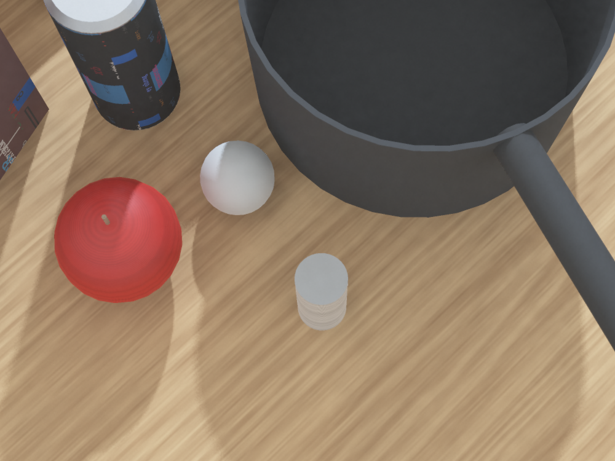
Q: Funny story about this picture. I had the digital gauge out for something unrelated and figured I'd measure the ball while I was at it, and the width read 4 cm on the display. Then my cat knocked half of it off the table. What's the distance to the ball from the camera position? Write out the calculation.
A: Actual span = 4.0 cm (as stated)
Edge pixels: (211, 203), (263, 152)
Apparent span = √((263 - 211)² + (203 - 152)²) = 73 px
Focal length ≈ 1120 px
Depth = focal length · actual span / apparent span = 1120 · 4.0 / 73 = 61.4 cm
